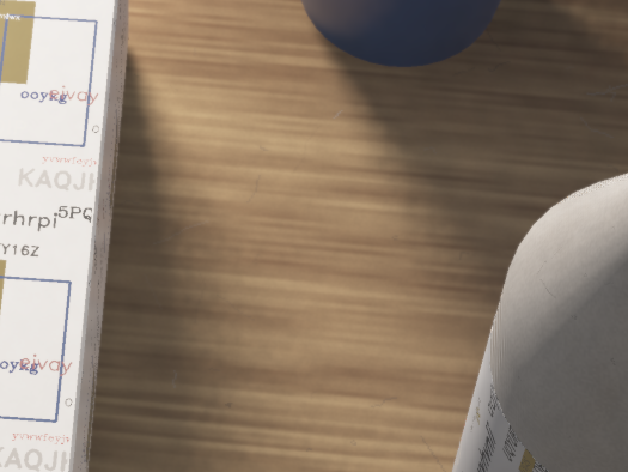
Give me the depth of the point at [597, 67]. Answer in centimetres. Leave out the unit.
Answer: 67.4
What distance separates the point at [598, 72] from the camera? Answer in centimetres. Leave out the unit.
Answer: 67.3
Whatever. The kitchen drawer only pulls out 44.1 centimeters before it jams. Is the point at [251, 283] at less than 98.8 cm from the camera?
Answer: Yes
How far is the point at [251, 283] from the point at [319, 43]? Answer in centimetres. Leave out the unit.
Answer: 7.2
